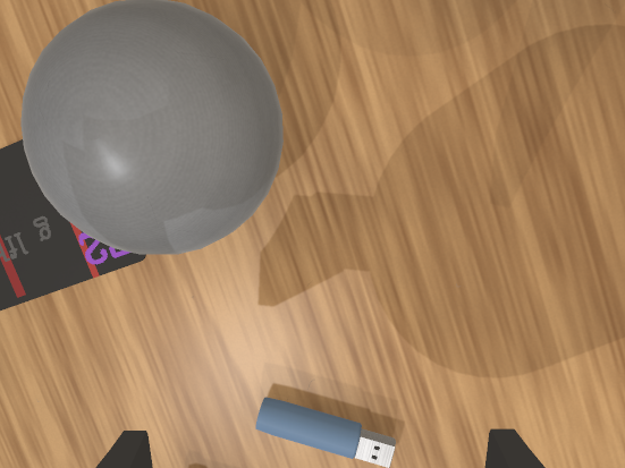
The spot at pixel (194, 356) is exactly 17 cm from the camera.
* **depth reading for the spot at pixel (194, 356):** 17 cm
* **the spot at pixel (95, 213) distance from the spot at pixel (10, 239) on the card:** 8.2 cm
